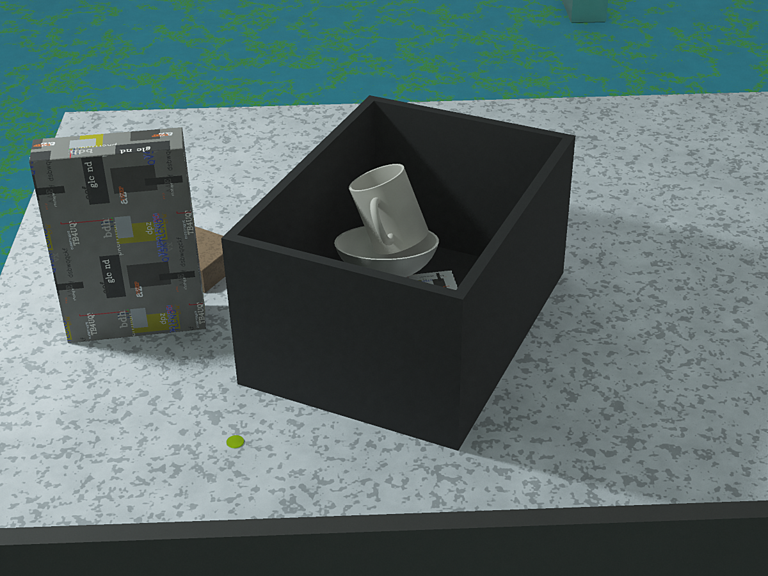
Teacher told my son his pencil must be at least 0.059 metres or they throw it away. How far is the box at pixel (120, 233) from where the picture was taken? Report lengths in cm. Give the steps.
Physical size: about 18.3 cm
Opposite edges: (47, 243), (194, 224)
Apparent size = sqrt((194 - 47)^2 + (243 - 224)^2) = 148 px
Focal length: about 1190 px
Distance = focal length * physical size / apparent size = 1190 * 18.3 / 148 = 147.1 cm
